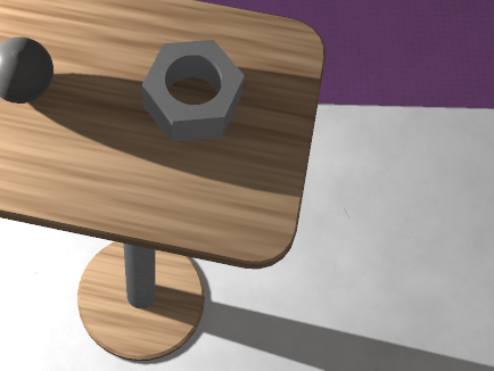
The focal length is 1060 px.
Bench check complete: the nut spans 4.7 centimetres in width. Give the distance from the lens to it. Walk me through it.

Real span ≈ 4.7 cm (as stated)
Opposite edges: (143, 94), (241, 86)
Span in pixels = √((241 - 143)² + (94 - 86)²) = 98 px
Distance from the camera = focal length × real span / span in pixels = 1060 × 4.7 / 98 = 50.8 cm
